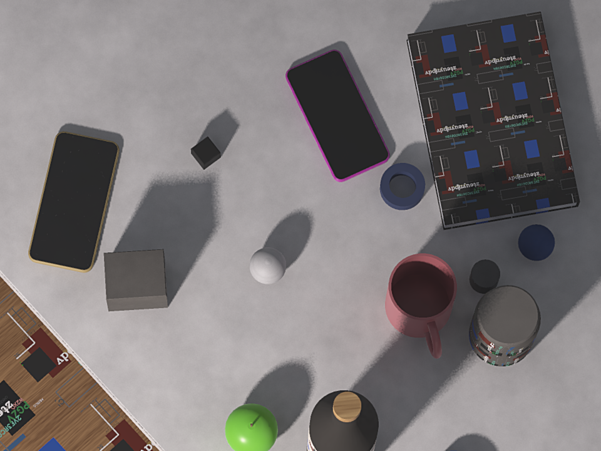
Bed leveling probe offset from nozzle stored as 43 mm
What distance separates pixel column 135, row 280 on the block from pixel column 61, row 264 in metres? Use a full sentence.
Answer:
The straight-line distance between pixel column 135, row 280 on the block and pixel column 61, row 264 is 0.11 meters.
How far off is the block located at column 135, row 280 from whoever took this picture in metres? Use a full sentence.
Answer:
The camera sees the block located at column 135, row 280 at a depth of 3.87 meters.
